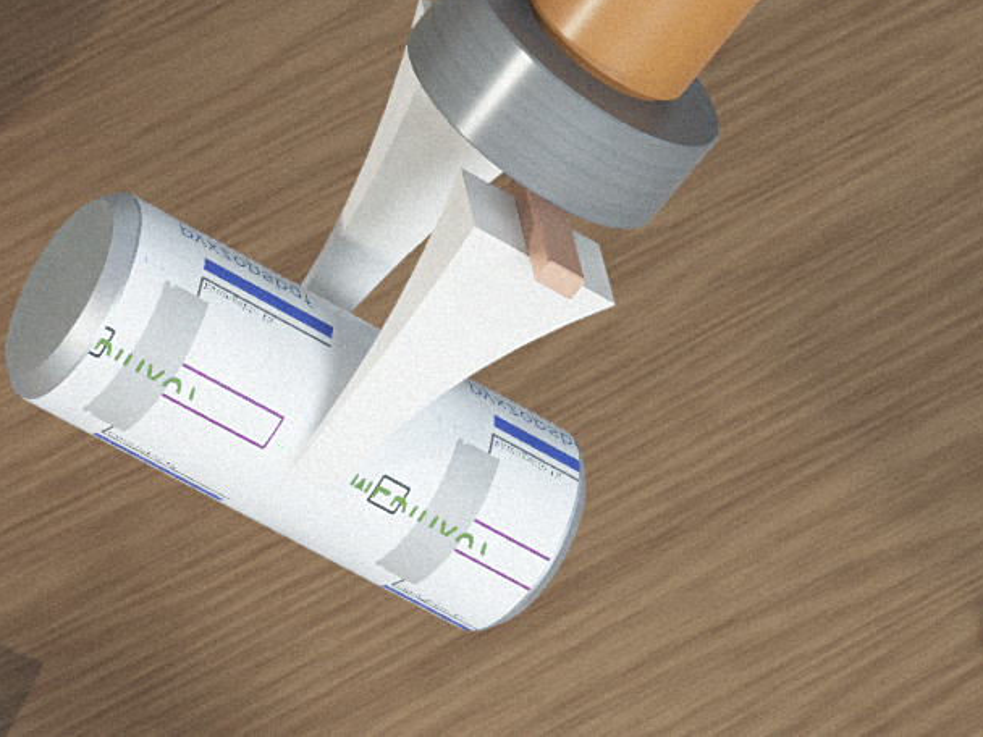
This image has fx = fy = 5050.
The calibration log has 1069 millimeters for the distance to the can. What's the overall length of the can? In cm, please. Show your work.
Depth = 106.9 cm (as stated)
Edges: (31, 271), (564, 556)
Size in the image = √((564 − 31)² + (556 − 271)²) = 604 px
Real size = depth × size in the image / focal length = 106.9 × 604 / 5050 = 12.8 cm
